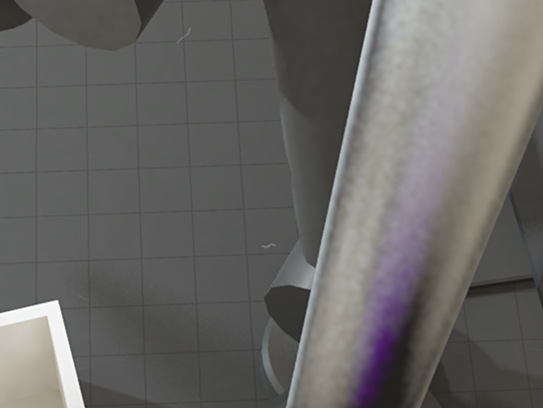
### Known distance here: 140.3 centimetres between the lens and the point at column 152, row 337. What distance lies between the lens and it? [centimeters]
Depth: 140.3 centimetres.

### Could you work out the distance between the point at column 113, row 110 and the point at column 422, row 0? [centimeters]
I get 89.7 centimetres.

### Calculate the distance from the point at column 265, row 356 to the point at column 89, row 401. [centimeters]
Straight line: 15.2 centimetres.

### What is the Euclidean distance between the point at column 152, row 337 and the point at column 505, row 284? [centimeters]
30.6 centimetres

